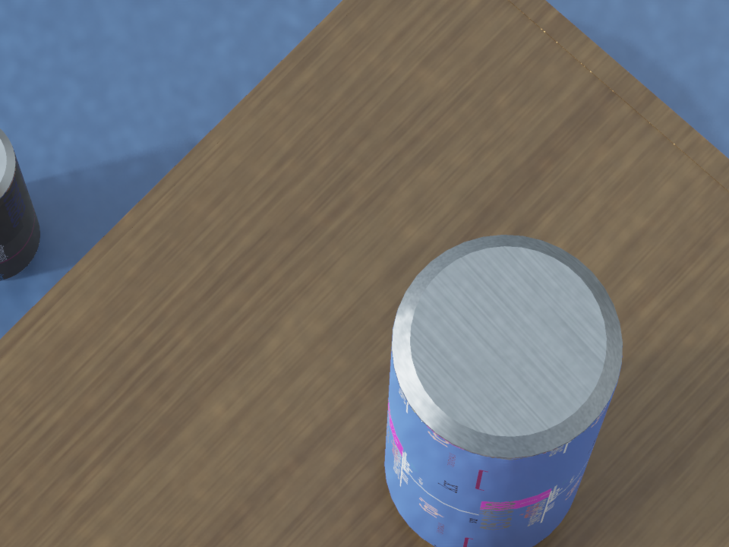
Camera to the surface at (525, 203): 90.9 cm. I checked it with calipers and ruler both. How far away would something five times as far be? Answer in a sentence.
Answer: That comes to 454.5 cm.
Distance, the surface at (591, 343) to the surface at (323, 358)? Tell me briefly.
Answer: Straight line: 16.9 cm.
